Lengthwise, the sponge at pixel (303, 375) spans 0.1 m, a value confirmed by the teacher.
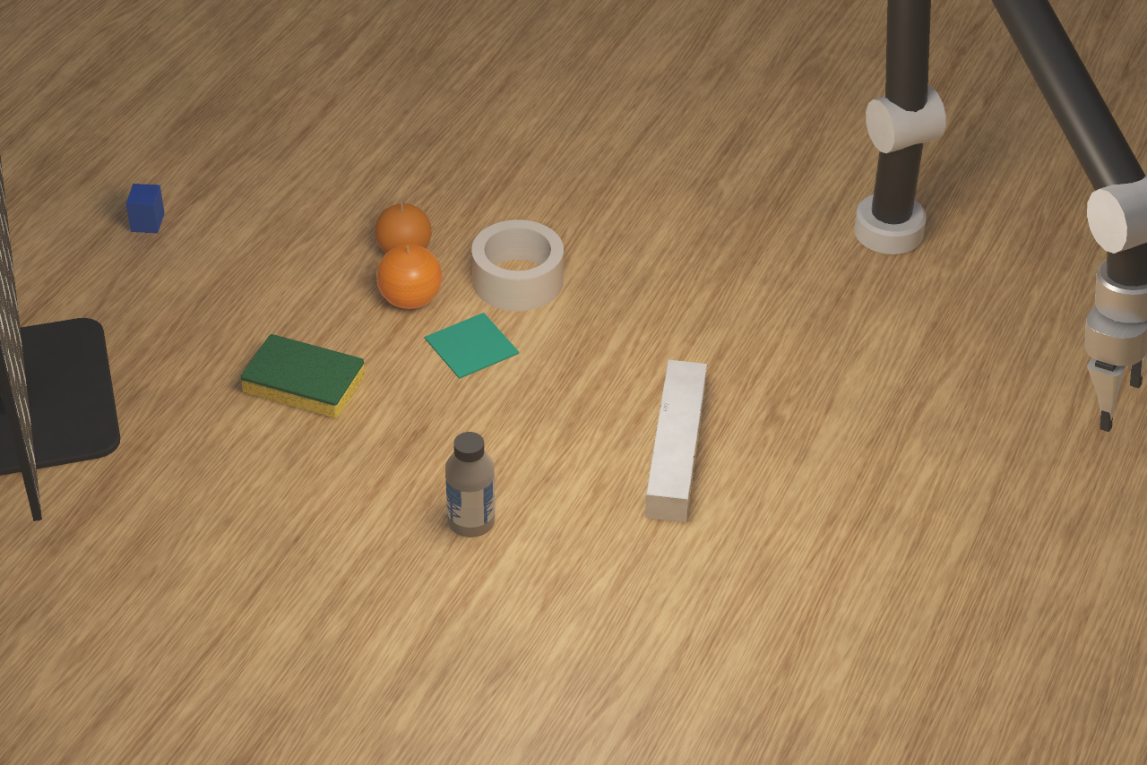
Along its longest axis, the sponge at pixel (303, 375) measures 0.1 m.
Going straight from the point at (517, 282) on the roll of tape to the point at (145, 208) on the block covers 0.38 m.
